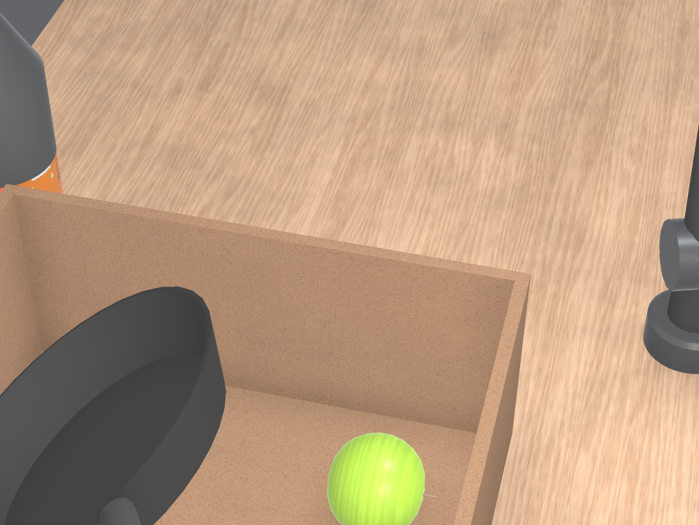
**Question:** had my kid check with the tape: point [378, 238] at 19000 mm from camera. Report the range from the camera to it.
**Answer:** I think there's been a mix-up: it looks like 1370 mm, not 19000 mm.

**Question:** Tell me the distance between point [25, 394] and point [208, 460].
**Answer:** About 158 mm.

